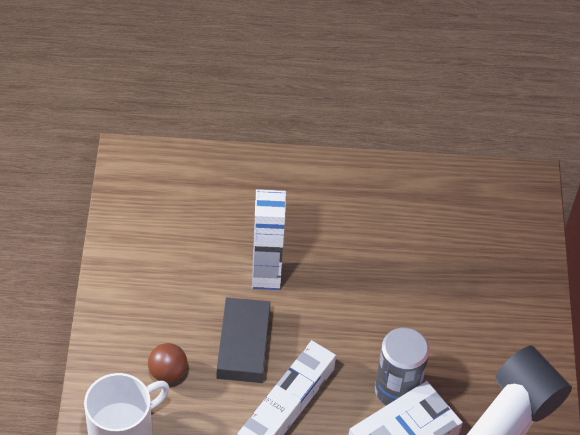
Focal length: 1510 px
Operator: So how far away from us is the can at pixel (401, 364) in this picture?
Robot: 2.07m
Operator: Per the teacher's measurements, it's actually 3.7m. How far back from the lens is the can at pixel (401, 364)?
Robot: 3.7m
